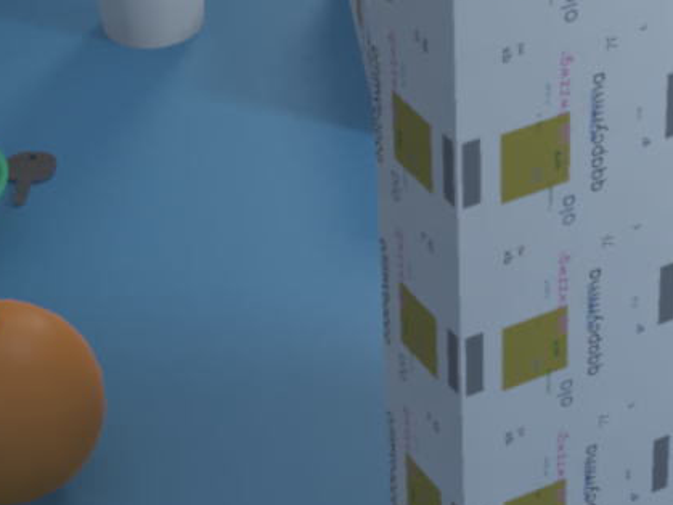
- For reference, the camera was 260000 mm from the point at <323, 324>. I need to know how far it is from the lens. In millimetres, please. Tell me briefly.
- That 260000 mm doesn't fit this picture. I'd estimate 1067 mm.
